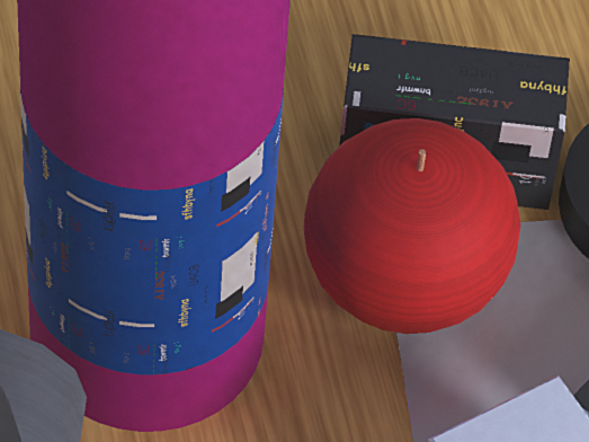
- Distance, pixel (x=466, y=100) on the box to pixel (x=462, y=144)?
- The segment joining pixel (x=466, y=100) on the box and pixel (x=462, y=144) has a length of 37 mm.
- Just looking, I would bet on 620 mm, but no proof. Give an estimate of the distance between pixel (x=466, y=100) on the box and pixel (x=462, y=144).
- In the real scene, pixel (x=466, y=100) on the box and pixel (x=462, y=144) are separated by 37 mm, point to point.
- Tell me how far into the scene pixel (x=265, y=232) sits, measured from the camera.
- In camera coordinates, pixel (x=265, y=232) has a depth of 1093 mm.
